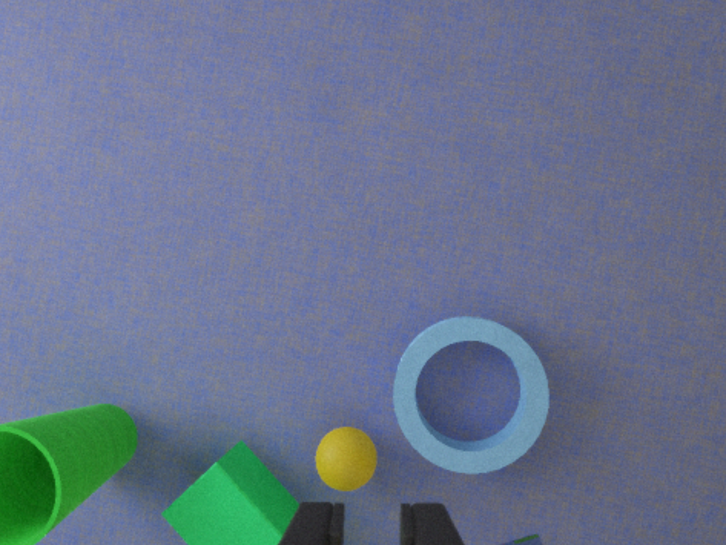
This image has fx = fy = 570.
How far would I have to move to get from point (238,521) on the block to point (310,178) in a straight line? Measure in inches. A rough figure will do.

~9 inches

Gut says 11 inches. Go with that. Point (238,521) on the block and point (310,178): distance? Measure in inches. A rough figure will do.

~9 inches

